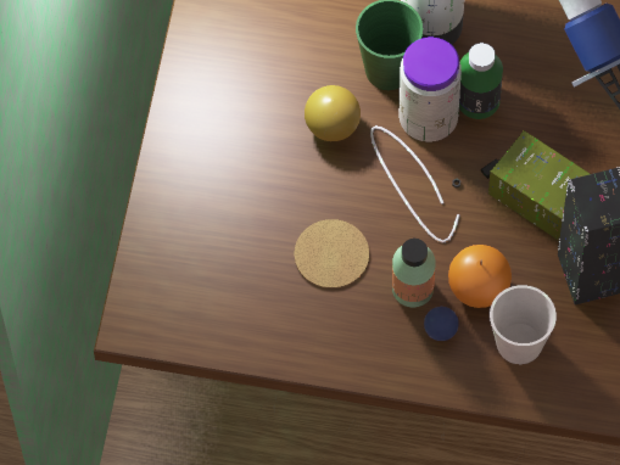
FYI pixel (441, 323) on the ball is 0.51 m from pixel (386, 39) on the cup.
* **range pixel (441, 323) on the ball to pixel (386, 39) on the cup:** 0.51 m
